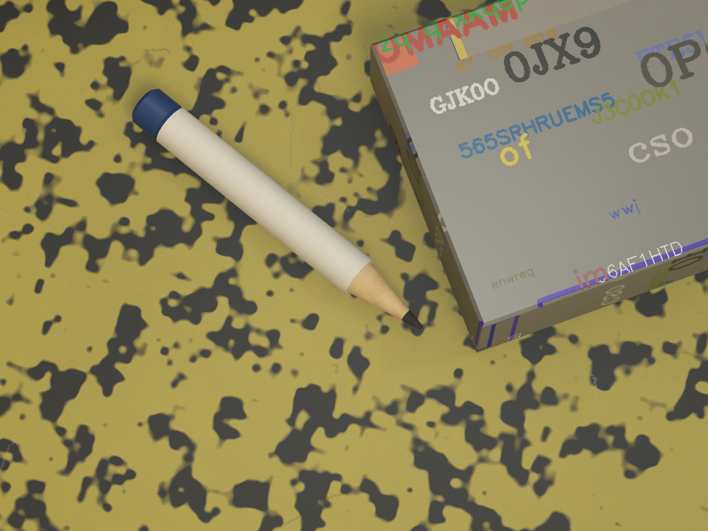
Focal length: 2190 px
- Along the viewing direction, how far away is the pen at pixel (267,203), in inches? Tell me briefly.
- Maybe 20.6 inches.
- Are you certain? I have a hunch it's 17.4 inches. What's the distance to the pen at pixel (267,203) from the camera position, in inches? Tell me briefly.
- Somewhere near 20.6 inches.
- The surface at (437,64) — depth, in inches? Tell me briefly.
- That's 20.3 inches.
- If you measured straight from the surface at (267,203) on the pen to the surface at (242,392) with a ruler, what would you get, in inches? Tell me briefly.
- roughly 1.8 inches
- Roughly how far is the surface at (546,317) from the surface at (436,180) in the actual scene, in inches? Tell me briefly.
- ~1.6 inches
